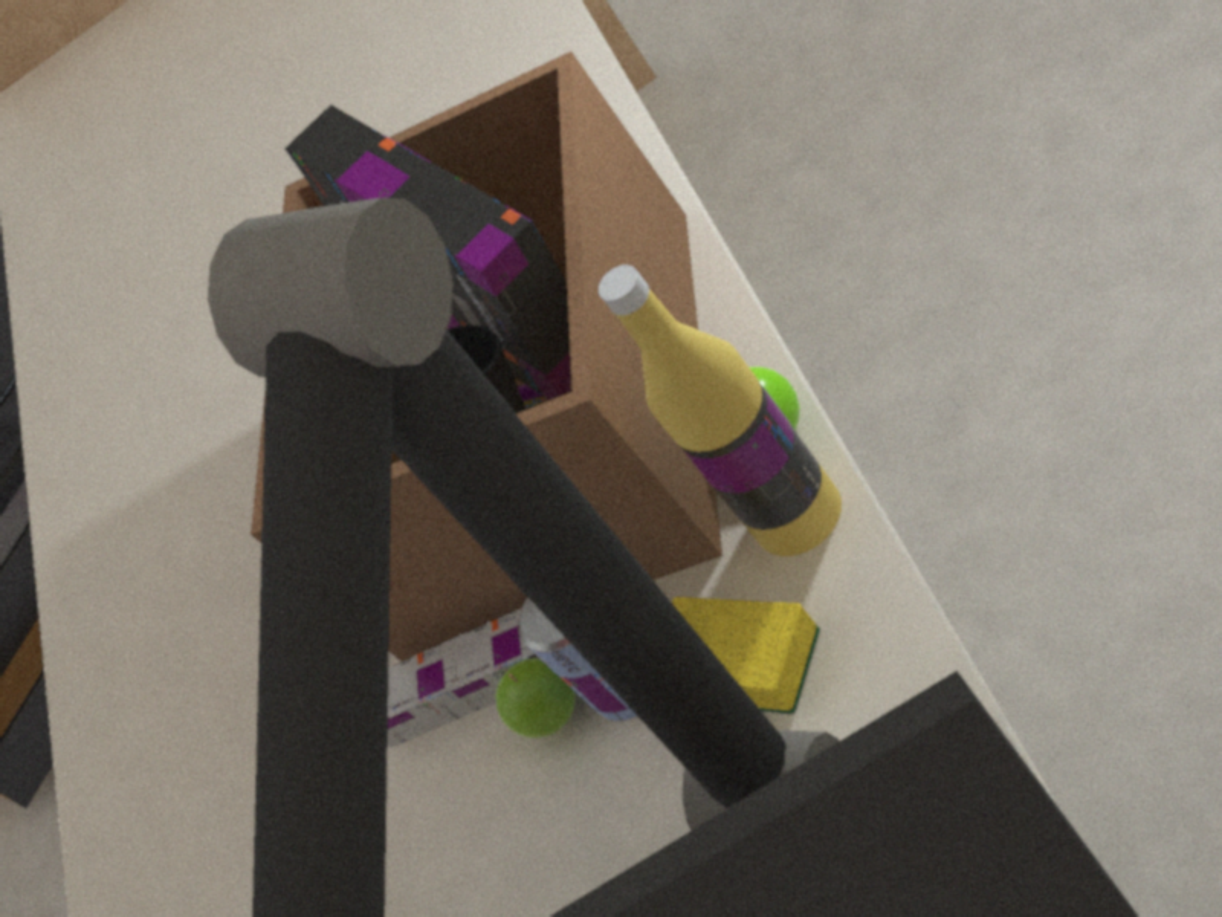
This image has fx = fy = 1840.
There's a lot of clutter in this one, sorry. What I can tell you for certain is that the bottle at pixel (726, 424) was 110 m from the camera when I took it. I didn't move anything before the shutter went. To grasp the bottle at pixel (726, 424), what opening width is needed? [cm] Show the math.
110 m can't be right, so I'll go by the picture.
Distance ≈ 132.4 cm
Opposite edges: (675, 439), (754, 376)
Apparent size = √((754 − 675)² + (439 − 376)²) = 101 px
Physical size = distance × apparent size / focal length = 132.4 × 101 / 1840 = 7.3 cm
